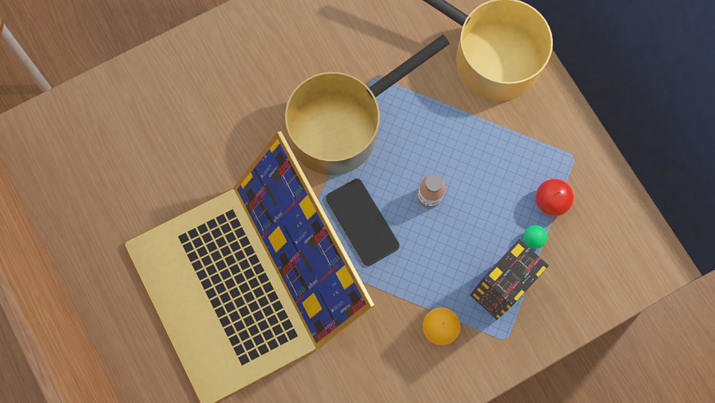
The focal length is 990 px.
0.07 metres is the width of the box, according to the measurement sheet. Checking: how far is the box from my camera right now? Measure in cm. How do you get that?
True span ≈ 7.0 cm (your figure)
Edge pixels: (494, 266), (523, 293)
Span in pixels = √((523 - 494)² + (293 - 266)²) = 40 px
Distance = focal length × true span / span in pixels = 990 × 7.0 / 40 = 173.2 cm
